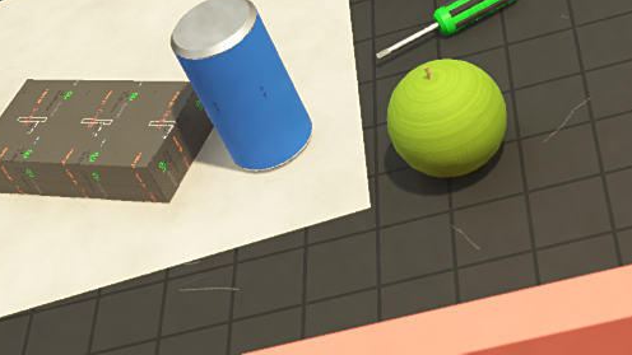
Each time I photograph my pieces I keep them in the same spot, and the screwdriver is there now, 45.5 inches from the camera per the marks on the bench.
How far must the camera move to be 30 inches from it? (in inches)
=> 15.5 inches
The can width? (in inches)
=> 2.6 inches
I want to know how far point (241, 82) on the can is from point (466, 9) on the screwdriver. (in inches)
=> 8.1 inches
